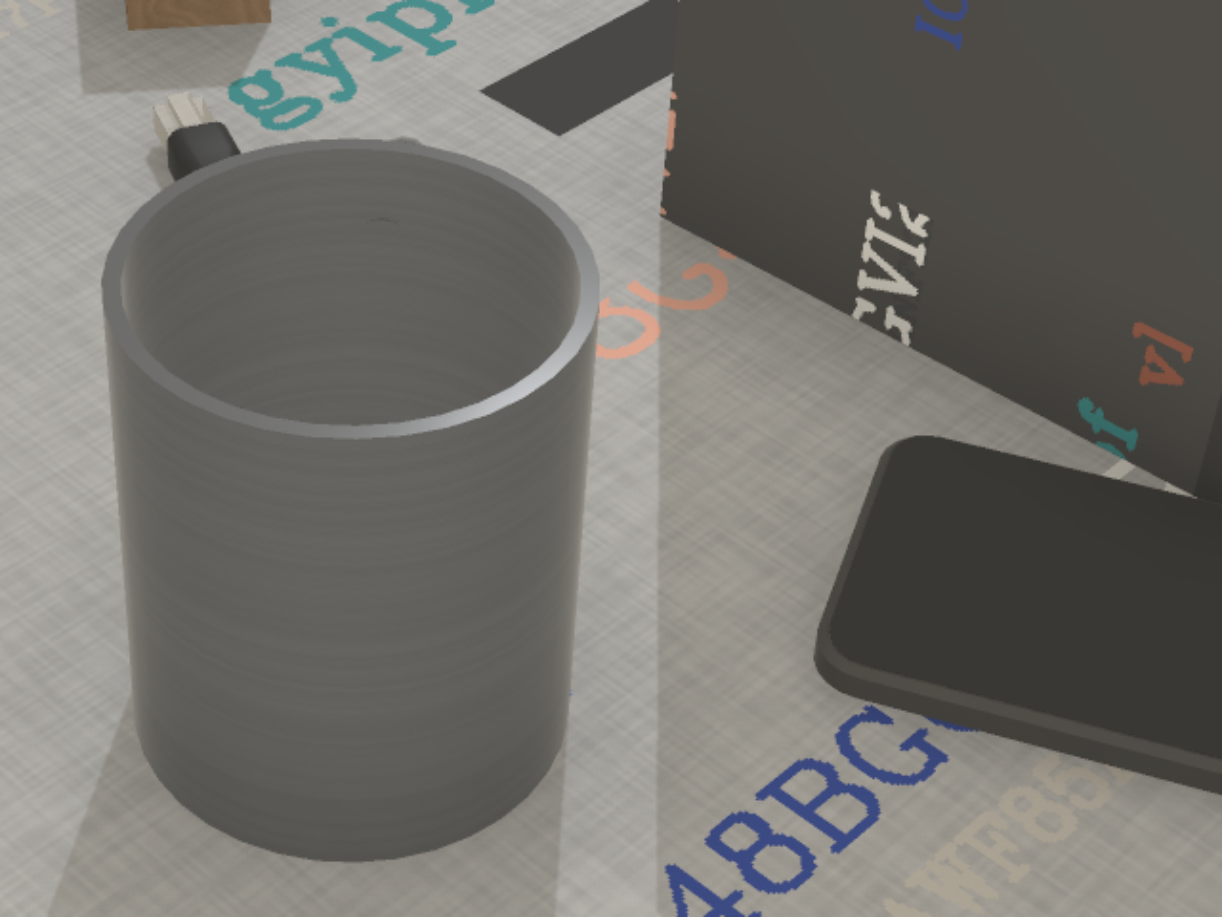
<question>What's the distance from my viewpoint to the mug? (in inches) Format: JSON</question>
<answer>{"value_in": 15.8}</answer>
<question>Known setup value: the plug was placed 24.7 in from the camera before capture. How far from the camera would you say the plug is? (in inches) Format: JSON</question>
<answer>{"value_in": 24.7}</answer>
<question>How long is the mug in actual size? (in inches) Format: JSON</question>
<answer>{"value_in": 5.1}</answer>
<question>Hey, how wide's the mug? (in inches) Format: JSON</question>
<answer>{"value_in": 3.1}</answer>
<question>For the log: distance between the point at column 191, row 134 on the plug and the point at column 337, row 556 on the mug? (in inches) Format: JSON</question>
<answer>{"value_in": 8.8}</answer>
